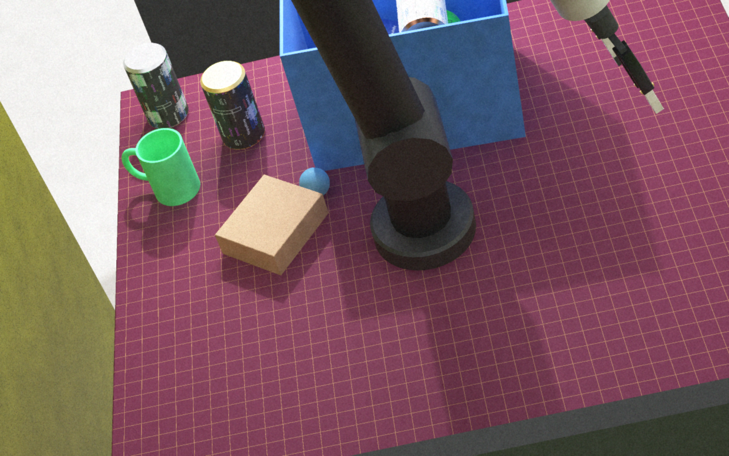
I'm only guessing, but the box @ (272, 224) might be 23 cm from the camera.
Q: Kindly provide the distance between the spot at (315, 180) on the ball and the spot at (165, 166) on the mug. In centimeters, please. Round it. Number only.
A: 21
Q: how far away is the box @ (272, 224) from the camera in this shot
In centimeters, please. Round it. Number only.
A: 173
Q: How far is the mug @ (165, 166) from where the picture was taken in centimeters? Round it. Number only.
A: 179
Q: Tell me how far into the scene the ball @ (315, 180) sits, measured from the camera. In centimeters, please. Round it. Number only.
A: 177
